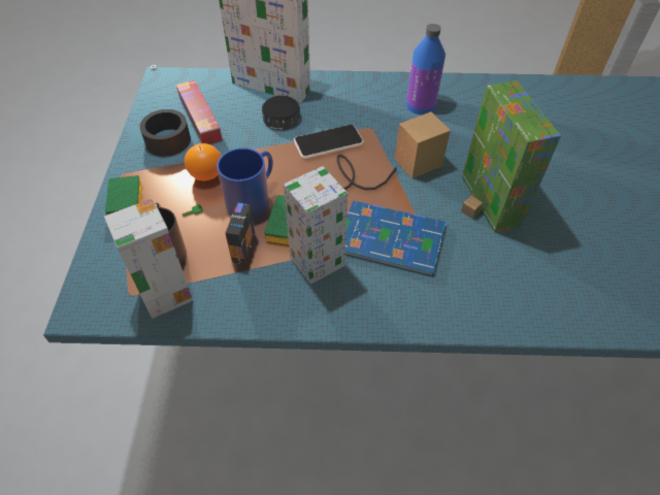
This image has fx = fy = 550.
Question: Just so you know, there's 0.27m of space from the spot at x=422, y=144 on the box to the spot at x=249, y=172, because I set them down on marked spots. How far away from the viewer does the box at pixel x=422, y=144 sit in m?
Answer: 0.846

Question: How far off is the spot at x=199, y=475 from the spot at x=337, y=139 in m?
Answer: 0.755

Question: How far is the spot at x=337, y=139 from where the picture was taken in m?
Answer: 0.944

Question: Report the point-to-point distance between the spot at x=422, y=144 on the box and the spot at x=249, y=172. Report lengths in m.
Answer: 0.27

